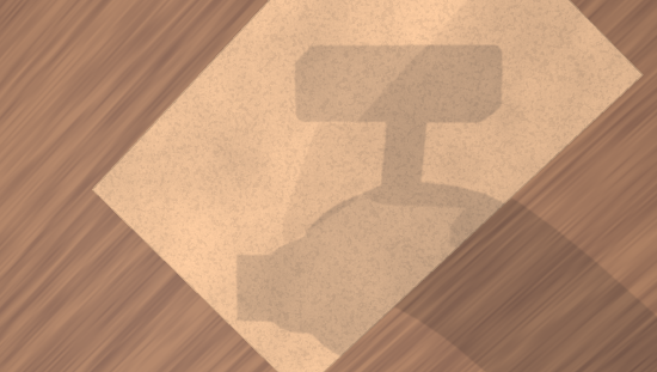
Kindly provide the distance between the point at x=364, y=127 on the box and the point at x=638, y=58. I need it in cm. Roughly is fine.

They're about 16 centimeters apart.

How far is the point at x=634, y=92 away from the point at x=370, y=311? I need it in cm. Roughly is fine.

Roughly 18 centimeters.

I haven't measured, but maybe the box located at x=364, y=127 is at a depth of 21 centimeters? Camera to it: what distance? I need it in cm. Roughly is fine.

It's about 20 centimeters away.

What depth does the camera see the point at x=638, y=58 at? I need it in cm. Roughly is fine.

I'd say 26 centimeters.

